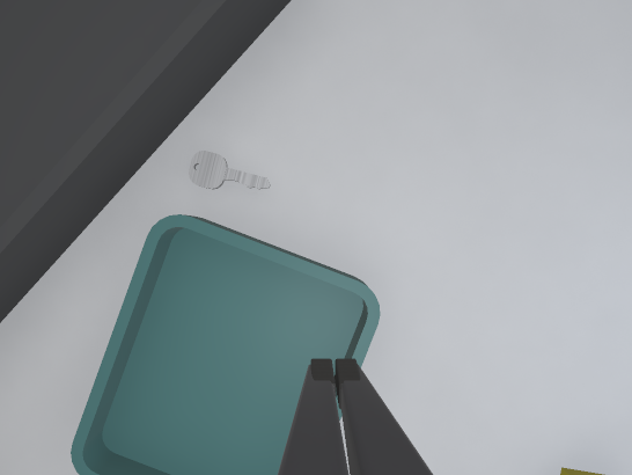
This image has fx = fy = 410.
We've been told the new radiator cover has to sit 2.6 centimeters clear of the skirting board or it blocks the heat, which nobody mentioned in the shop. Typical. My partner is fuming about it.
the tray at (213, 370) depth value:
23.9 centimeters
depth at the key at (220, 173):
23.7 centimeters
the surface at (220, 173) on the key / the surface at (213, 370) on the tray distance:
11.5 centimeters
